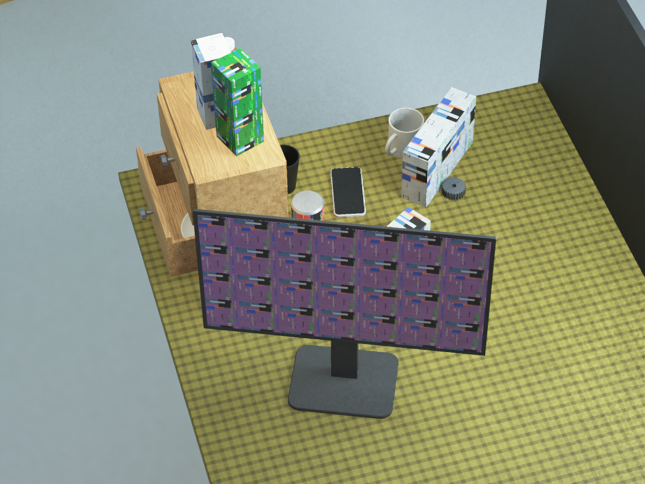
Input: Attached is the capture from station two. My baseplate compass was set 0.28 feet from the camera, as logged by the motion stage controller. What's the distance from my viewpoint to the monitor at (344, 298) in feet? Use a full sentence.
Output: The depth of the monitor at (344, 298) is 11.8 feet.
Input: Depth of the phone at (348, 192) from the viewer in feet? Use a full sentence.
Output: Measured from the camera, the phone at (348, 192) is 13.7 feet away.
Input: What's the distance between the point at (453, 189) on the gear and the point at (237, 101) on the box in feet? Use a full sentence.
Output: Measured point to point, the point at (453, 189) on the gear and the point at (237, 101) on the box are 2.2 feet apart.
